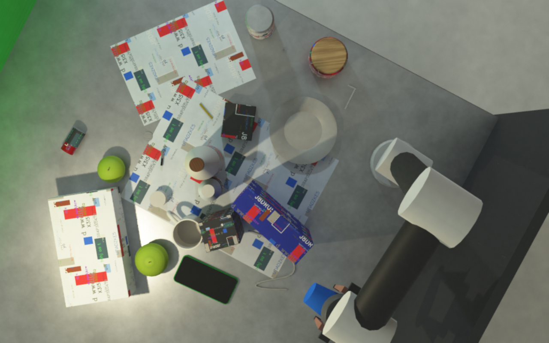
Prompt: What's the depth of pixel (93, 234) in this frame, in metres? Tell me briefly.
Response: The range from the camera to pixel (93, 234) is 1.9 meters.

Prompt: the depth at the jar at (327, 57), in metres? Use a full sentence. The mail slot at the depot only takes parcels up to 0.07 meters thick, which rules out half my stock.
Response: The camera is separated from the jar at (327, 57) by 1.86 meters.

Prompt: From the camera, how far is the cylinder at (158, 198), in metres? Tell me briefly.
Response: The cylinder at (158, 198) sits 1.96 meters from the camera.

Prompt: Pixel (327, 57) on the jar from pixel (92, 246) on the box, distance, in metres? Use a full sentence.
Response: The Euclidean distance from pixel (327, 57) on the jar to pixel (92, 246) on the box measures 0.7 meters.

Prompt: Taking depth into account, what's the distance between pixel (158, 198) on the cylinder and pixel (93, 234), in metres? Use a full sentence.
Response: In the real scene, pixel (158, 198) on the cylinder and pixel (93, 234) are separated by 0.18 meters, point to point.

